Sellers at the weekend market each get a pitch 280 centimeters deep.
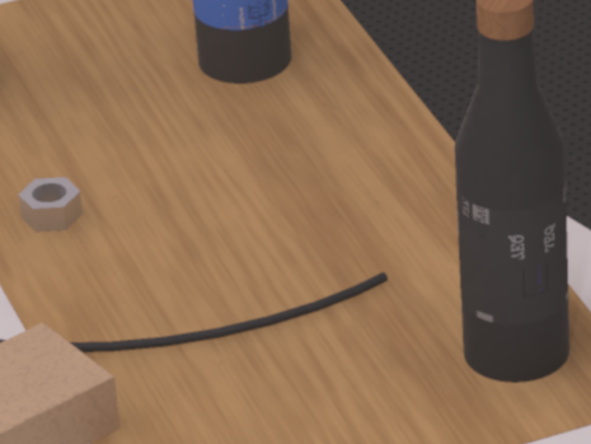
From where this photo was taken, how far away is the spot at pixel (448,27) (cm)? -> 411 cm.
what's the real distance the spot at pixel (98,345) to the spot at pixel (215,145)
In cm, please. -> 22 cm.
